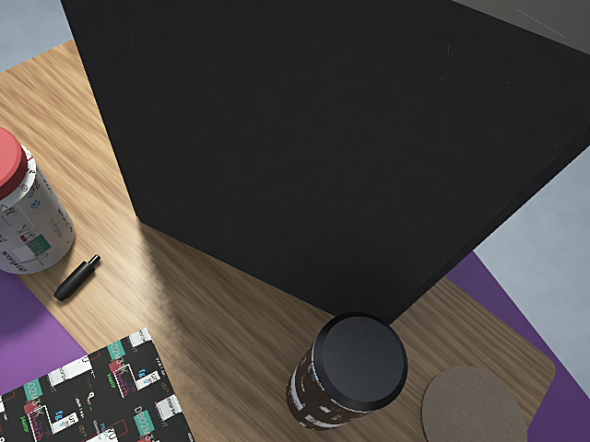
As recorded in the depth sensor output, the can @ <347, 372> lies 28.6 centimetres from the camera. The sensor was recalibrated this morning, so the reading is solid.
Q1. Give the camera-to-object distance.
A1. 28.6 centimetres

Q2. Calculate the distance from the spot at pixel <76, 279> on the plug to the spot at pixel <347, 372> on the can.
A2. 30.5 centimetres

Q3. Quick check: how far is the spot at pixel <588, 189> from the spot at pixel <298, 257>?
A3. 205.5 centimetres

